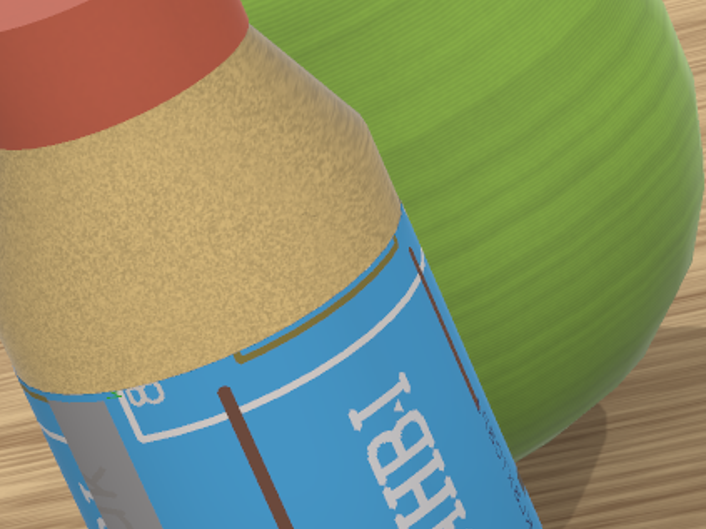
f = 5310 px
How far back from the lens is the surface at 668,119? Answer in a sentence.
Its depth is about 23.5 in.
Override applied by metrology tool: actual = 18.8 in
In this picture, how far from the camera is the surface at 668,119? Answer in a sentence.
It's 18.8 in away.
